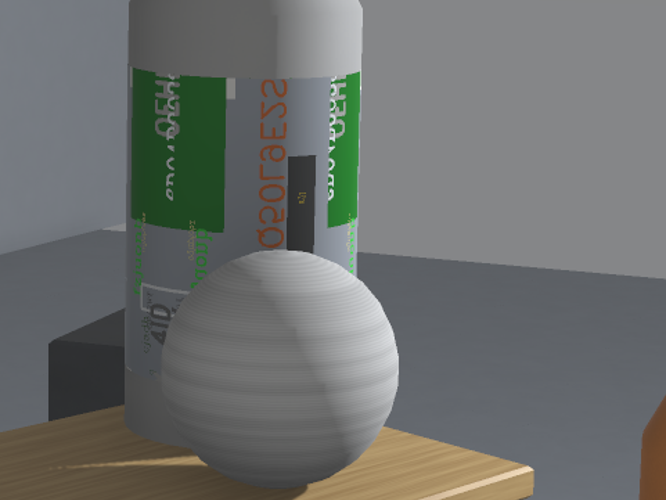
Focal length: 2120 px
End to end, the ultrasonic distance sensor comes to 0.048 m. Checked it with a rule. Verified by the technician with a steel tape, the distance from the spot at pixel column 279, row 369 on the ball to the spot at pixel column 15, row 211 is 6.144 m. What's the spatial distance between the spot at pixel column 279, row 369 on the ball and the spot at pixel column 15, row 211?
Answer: 6.144 m
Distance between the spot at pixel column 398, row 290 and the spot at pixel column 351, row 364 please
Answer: approximately 5.614 m
